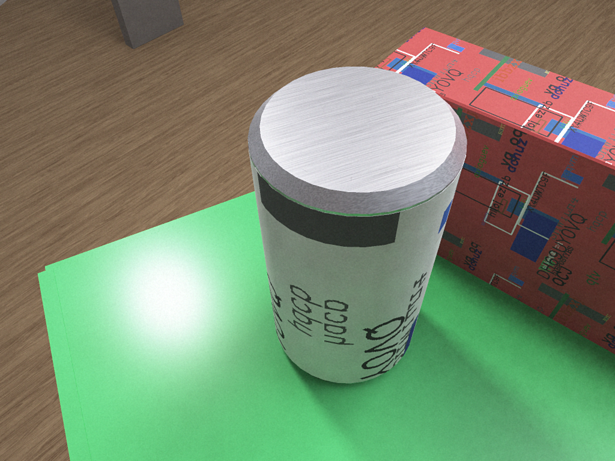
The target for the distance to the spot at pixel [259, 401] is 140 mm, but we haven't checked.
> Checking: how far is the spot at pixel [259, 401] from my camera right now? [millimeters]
The z-distance from the camera to the spot at pixel [259, 401] is 221 mm.
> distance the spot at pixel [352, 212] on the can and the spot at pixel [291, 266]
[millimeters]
Between the spot at pixel [352, 212] on the can and the spot at pixel [291, 266], the distance is 39 mm.
